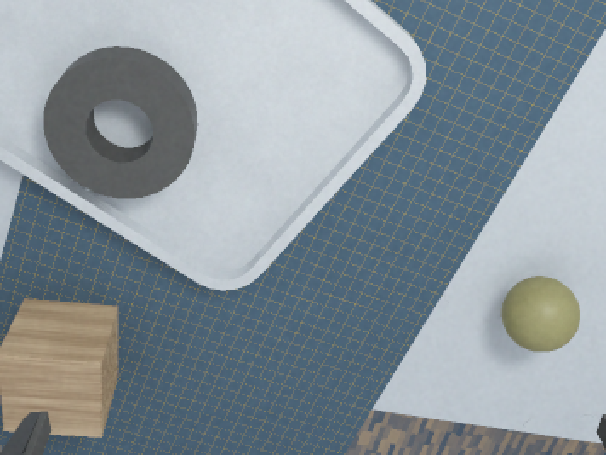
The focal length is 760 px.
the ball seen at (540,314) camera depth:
16 inches.
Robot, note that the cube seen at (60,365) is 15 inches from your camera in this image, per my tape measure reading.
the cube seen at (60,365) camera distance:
15 inches.
